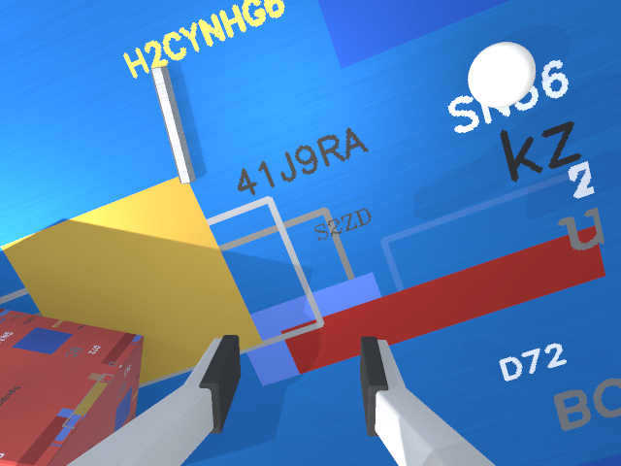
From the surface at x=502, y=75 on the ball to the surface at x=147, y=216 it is 18 centimetres.
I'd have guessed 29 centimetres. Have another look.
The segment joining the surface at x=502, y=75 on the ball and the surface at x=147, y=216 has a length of 18 centimetres.
